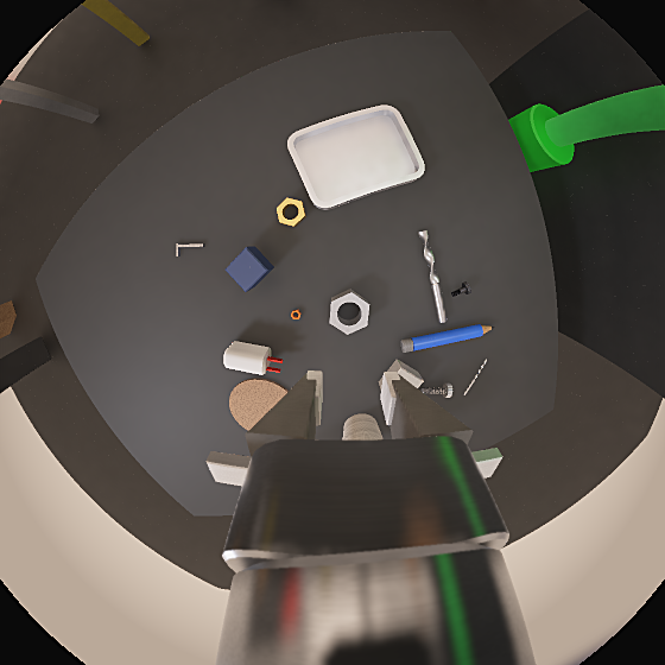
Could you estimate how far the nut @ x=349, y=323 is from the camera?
26.8 cm.
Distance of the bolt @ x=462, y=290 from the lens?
25.8 cm.
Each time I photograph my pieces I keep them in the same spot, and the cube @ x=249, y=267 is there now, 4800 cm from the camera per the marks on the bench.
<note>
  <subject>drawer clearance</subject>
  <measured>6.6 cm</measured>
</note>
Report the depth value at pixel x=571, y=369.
122.1 cm.
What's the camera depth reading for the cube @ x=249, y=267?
I think there's been a mix-up: it looks like 23 cm, not 4800 cm.
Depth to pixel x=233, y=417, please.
32.8 cm.
